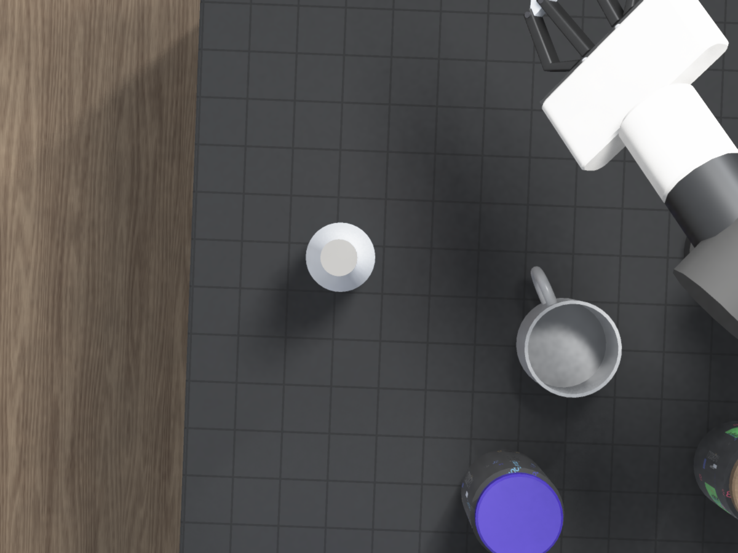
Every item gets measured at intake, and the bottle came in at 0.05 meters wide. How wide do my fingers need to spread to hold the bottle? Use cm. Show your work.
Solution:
Real size ≈ 5.0 cm, as given
There's nothing to calculate: the width is 5.0 cm.
